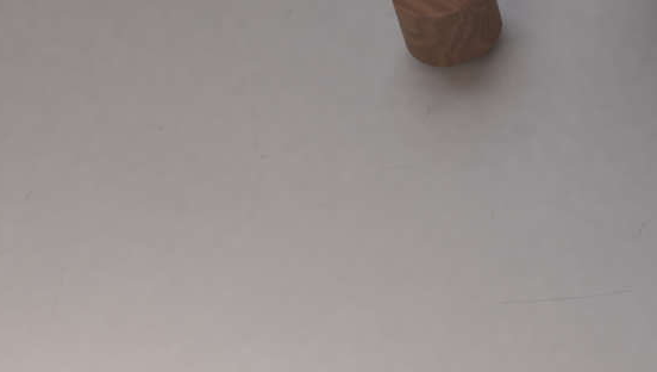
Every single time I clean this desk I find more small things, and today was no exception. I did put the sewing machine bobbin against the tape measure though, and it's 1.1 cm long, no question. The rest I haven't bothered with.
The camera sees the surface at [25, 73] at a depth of 116.8 cm.
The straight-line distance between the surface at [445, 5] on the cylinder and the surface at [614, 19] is 8.1 cm.
